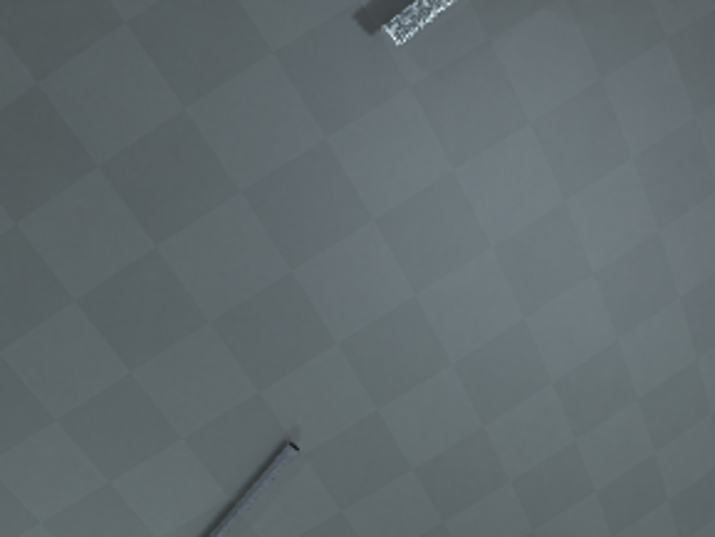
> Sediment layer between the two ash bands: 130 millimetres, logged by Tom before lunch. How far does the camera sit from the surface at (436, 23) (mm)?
190 millimetres
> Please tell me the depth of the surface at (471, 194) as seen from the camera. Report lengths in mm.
206 millimetres
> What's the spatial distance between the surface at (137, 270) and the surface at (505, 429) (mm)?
113 millimetres
